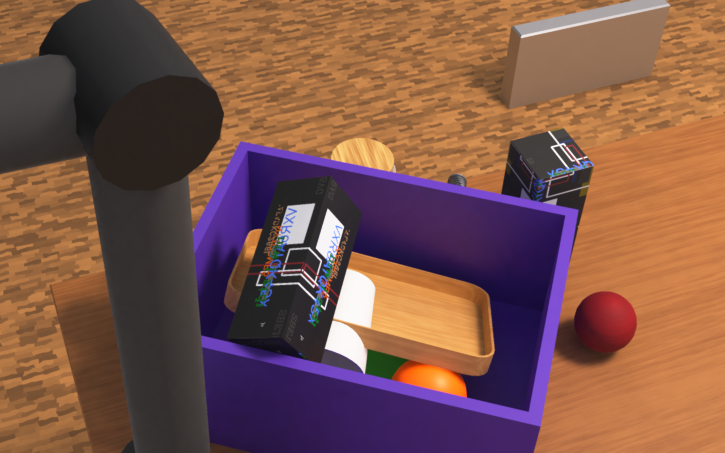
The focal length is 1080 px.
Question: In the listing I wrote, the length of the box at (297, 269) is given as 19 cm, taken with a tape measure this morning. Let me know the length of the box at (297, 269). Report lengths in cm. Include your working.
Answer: Actual span = 19.0 cm (from the question)
There's nothing to calculate: the length is 19.0 cm.
